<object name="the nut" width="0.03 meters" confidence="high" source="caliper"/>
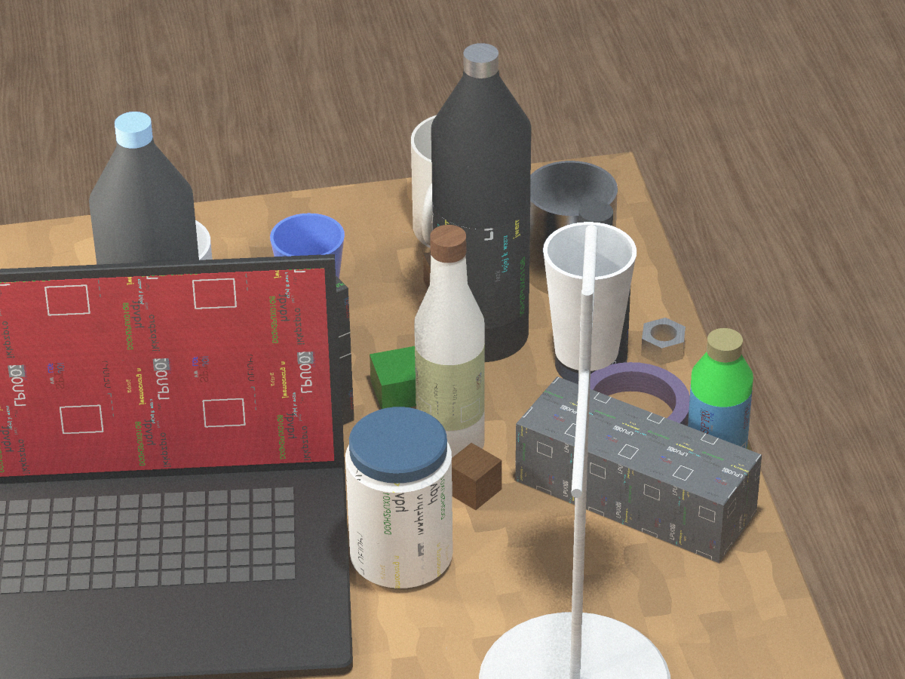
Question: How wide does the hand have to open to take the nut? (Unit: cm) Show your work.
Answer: Physical span ≈ 3.0 cm (given)
There's nothing to calculate: the width is 3.0 cm.
